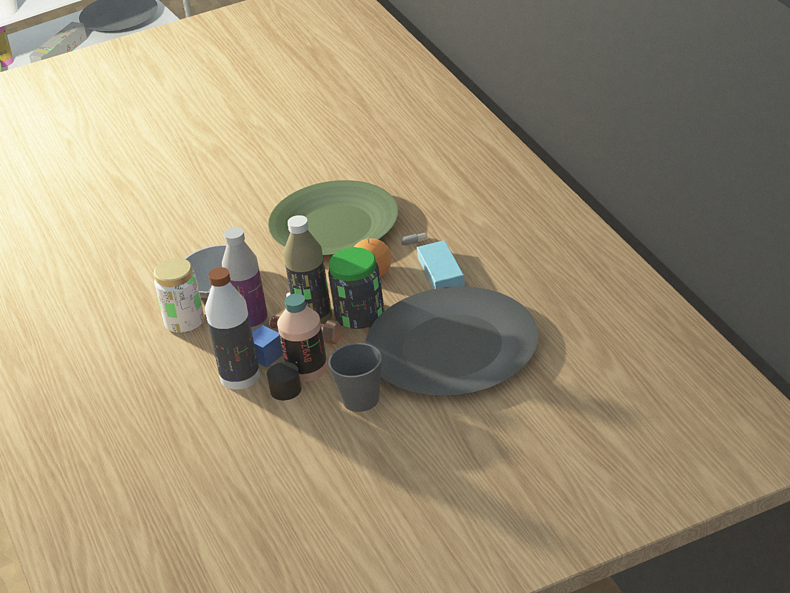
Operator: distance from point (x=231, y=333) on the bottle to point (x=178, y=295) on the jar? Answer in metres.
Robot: 0.18 m
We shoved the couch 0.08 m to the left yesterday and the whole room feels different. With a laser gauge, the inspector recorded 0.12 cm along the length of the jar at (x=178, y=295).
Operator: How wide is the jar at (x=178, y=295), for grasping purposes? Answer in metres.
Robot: 0.06 m
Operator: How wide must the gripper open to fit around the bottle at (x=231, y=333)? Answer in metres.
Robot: 0.06 m
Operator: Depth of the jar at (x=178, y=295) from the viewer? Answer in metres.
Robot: 2.59 m
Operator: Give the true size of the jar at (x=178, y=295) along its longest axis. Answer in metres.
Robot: That 0.12 cm doesn't fit this picture. I'd estimate 0.12 m.
